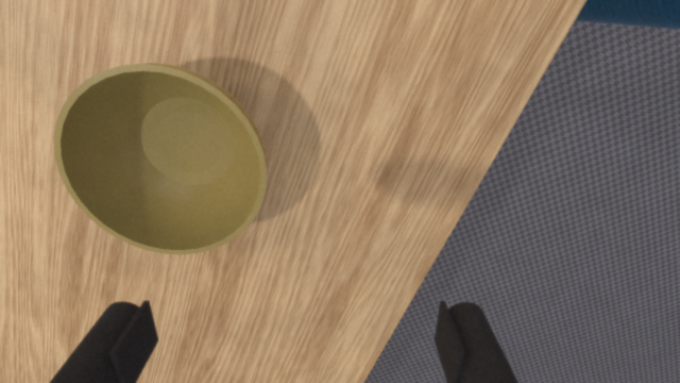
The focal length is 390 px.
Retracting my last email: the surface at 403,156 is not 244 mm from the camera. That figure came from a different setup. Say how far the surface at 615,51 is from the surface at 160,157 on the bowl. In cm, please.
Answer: 105.7 cm.
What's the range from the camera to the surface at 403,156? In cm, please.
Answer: 24.1 cm.
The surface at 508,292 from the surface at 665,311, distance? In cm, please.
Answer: 56.2 cm.
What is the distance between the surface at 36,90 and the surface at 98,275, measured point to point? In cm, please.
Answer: 12.7 cm.
